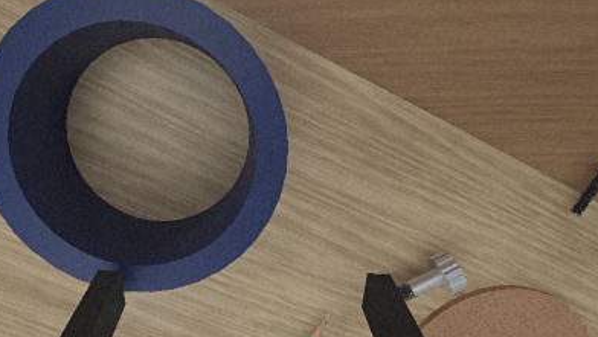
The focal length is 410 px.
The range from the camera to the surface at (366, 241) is 7.7 inches.
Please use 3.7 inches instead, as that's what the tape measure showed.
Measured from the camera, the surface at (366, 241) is 3.7 inches away.
